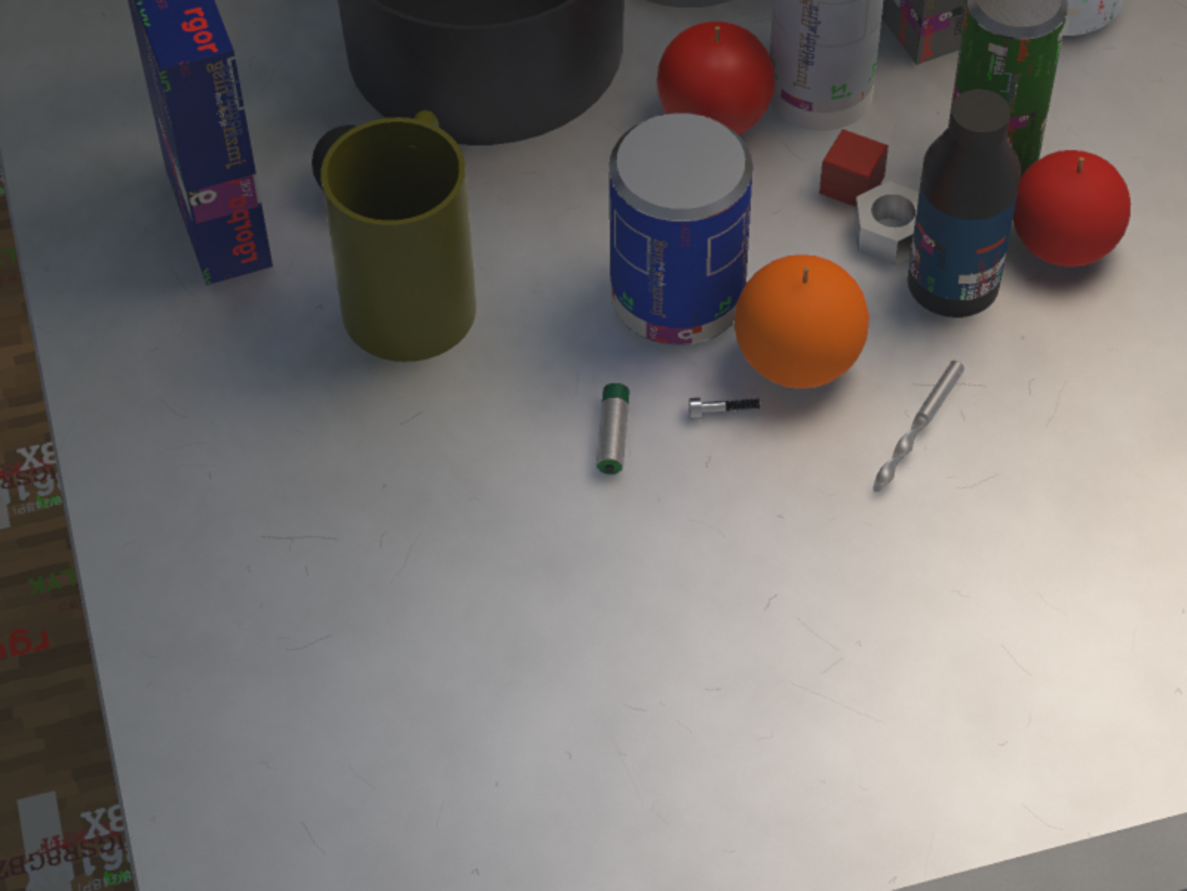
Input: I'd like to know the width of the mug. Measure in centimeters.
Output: Edge to edge, the mug spans 7 centimeters.
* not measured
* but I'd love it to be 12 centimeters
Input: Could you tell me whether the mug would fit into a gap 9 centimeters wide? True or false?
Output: True
